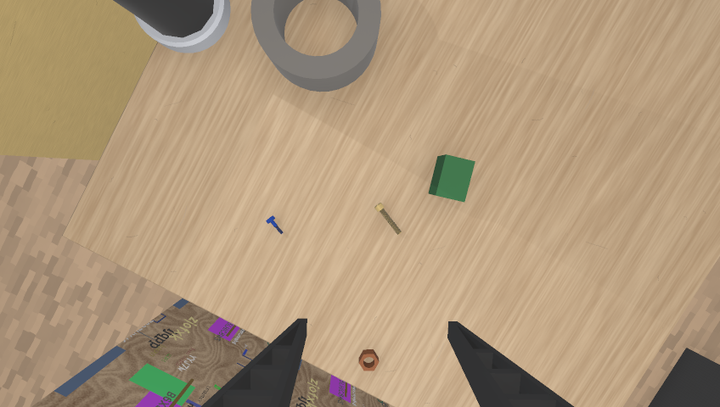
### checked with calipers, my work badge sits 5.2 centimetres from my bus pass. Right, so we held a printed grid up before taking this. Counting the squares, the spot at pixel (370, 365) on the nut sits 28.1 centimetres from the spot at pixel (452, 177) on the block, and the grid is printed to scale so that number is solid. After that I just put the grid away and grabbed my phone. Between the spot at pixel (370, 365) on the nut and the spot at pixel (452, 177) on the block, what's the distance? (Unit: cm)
28.1

